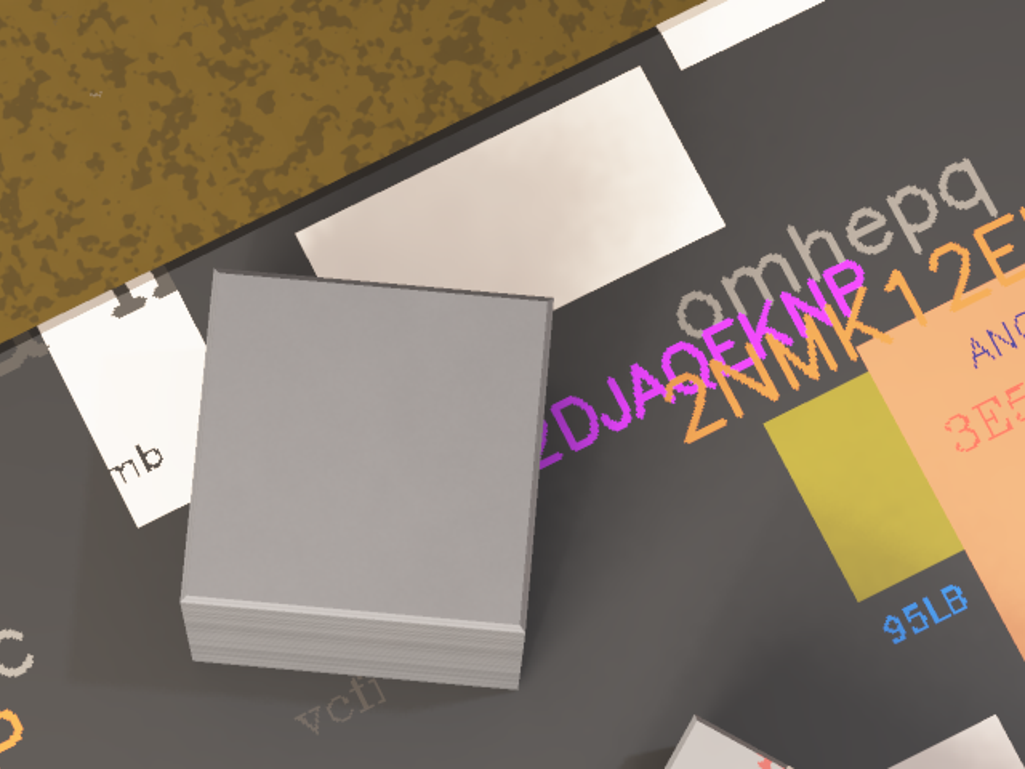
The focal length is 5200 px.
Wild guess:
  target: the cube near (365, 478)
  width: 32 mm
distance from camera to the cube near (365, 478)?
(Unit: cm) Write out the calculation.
Real span ≈ 4.9 cm
Edges: (194, 463), (535, 493)
Apparent span = √((535 - 194)² + (493 - 463)²) = 342 px
Distance = focal length × real span / apparent span = 5200 × 4.9 / 342 = 74.5 cm
